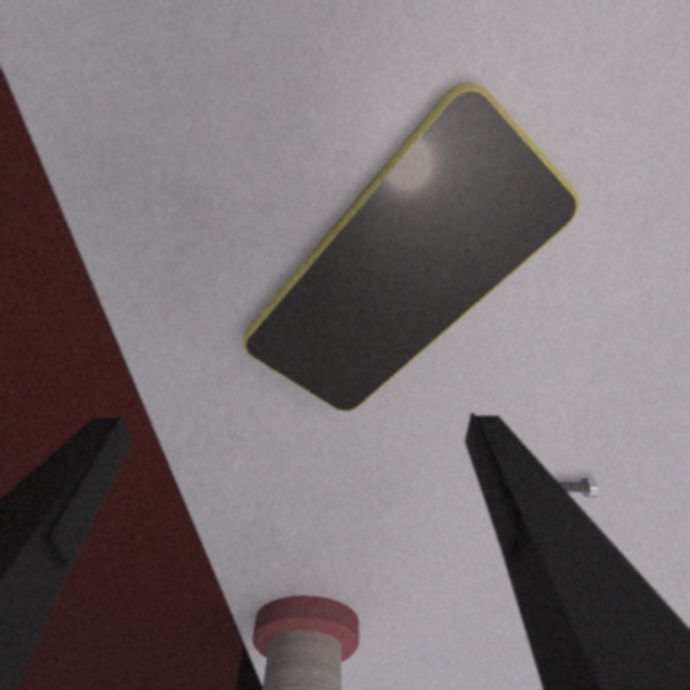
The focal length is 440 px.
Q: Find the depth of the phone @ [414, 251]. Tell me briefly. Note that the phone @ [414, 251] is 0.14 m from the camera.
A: That's 0.14 m.
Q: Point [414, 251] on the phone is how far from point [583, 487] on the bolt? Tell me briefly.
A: Straight line: 0.147 m.
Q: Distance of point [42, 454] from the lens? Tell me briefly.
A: 0.966 m from the camera.
